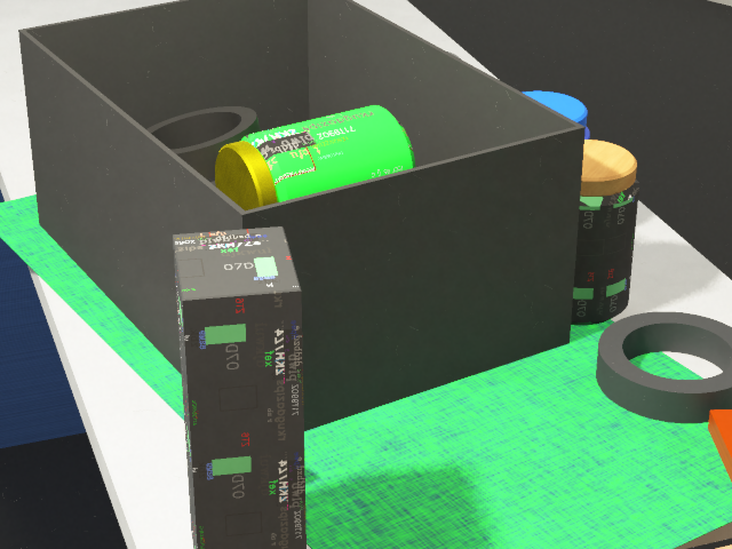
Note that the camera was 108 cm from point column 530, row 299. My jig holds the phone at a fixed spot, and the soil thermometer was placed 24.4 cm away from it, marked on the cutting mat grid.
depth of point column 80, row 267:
121.5 cm
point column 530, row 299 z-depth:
108 cm
